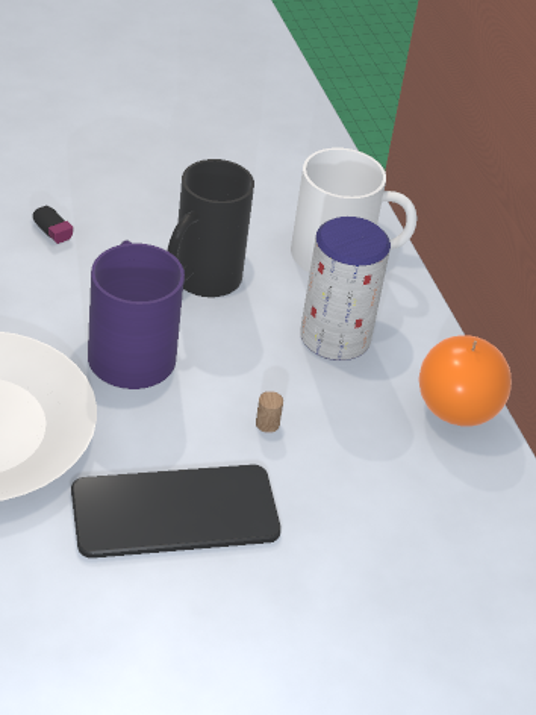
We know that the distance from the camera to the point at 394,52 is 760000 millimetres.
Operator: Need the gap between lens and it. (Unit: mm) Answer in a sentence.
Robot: That 760000 millimetres doesn't fit this picture. I'd estimate 3512 millimetres.
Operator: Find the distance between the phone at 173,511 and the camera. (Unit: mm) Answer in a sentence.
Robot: Its depth is about 1193 millimetres.
